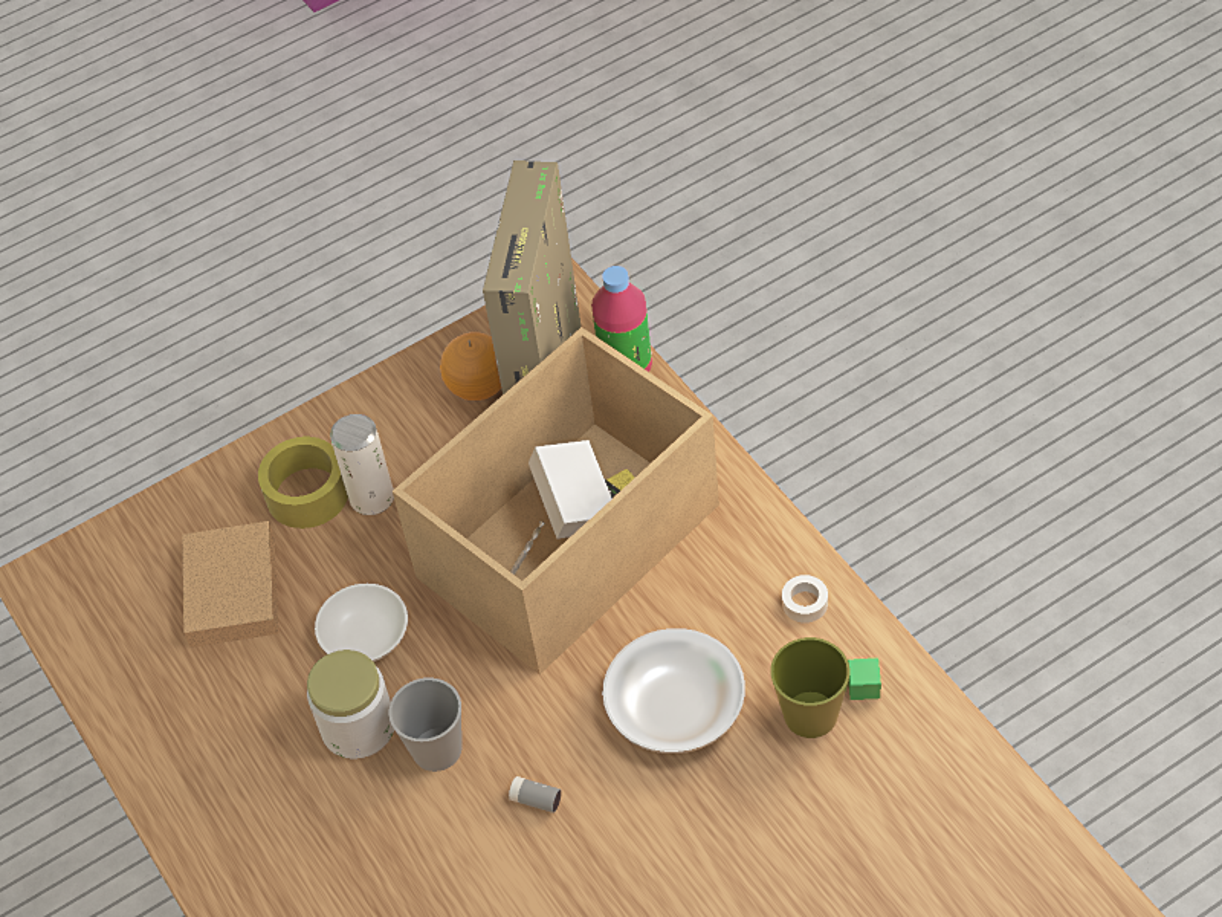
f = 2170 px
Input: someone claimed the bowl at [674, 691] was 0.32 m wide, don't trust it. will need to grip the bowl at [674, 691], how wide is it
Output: 0.15 m.
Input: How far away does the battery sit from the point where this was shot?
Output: 2.29 m.
